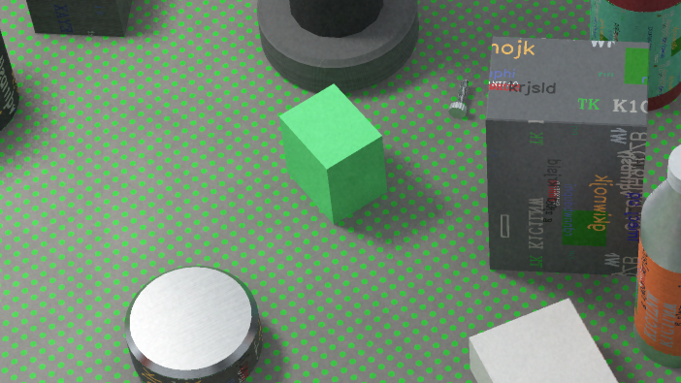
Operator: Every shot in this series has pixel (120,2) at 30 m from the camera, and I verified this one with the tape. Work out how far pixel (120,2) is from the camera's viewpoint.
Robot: 30 m can't be right. It looks like about 1.59 m.
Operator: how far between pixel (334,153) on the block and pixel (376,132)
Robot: 0.03 m
